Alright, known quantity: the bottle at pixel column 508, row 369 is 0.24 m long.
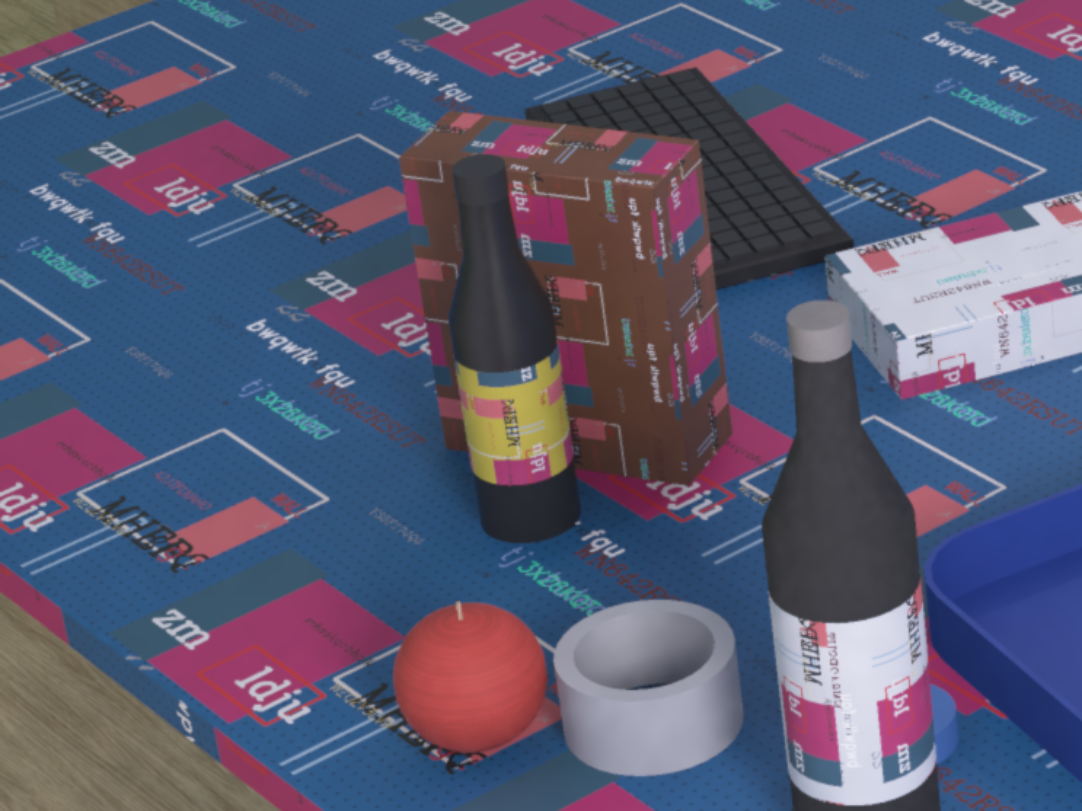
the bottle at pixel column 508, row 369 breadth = 0.06 m.
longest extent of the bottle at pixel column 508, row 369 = 0.24 m.
